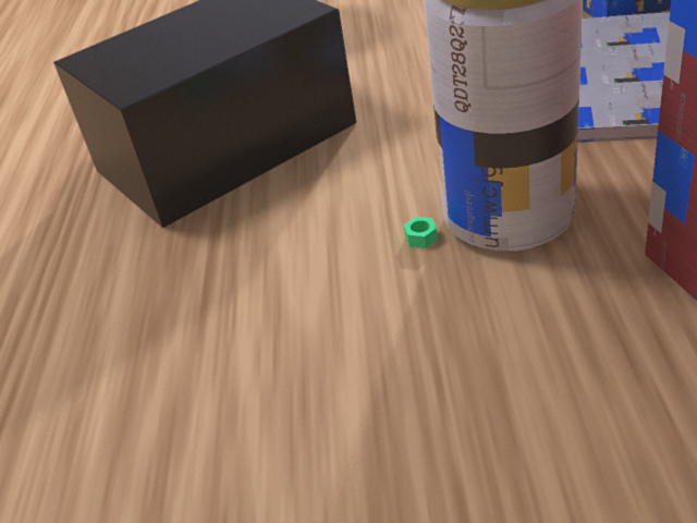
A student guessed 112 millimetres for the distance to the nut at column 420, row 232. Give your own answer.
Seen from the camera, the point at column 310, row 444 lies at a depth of 364 millimetres.
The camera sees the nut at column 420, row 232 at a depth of 451 millimetres.
